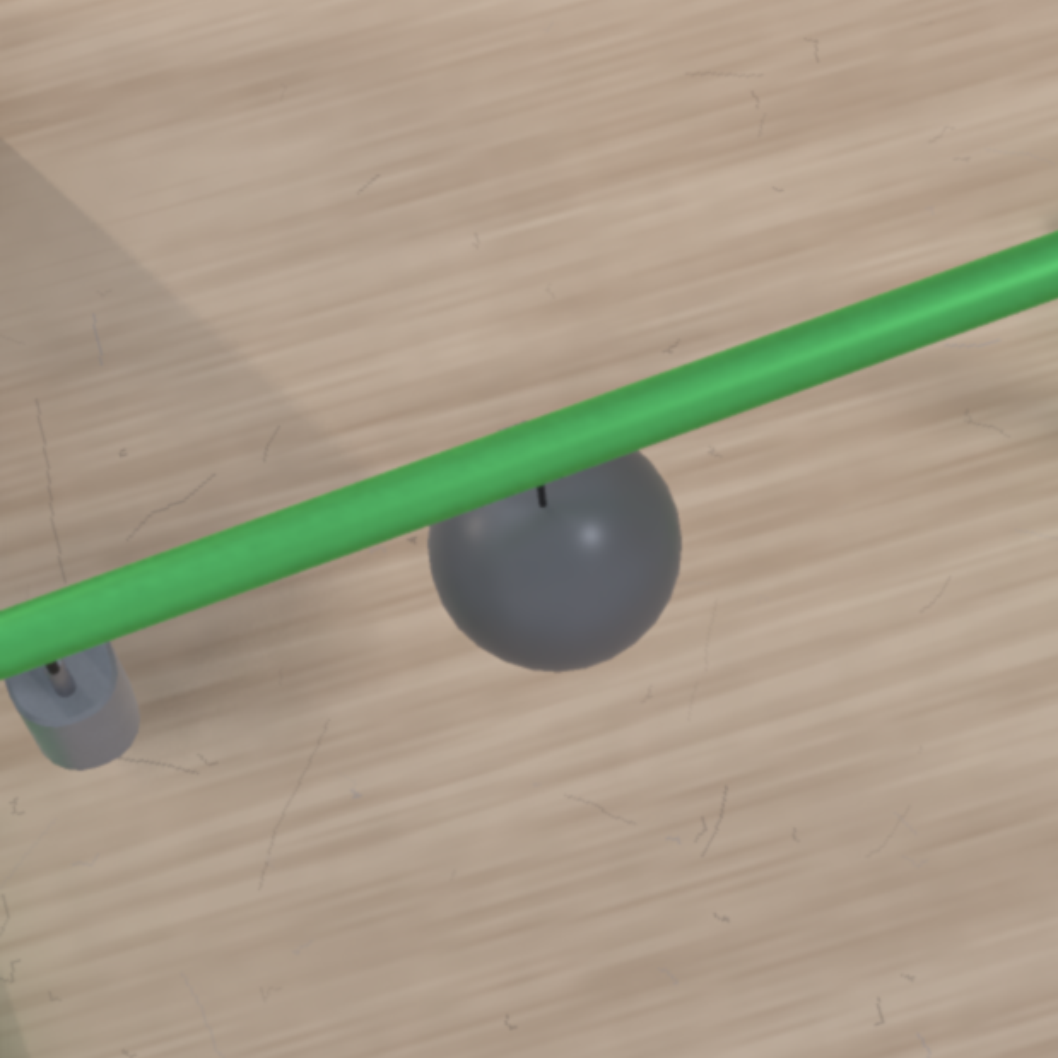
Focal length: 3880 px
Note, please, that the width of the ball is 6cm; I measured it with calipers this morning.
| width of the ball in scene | 6cm |
